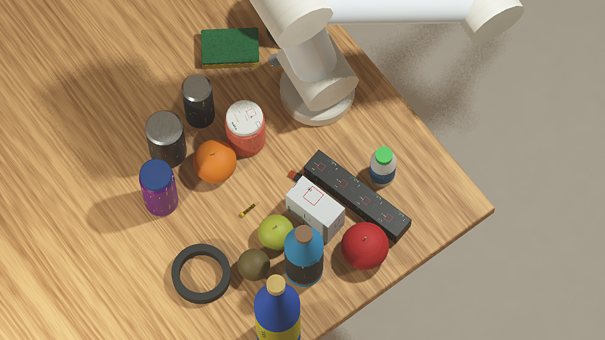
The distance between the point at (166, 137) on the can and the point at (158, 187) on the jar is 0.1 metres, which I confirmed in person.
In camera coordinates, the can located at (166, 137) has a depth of 3.23 metres.
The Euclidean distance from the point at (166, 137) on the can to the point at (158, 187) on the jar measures 0.1 metres.
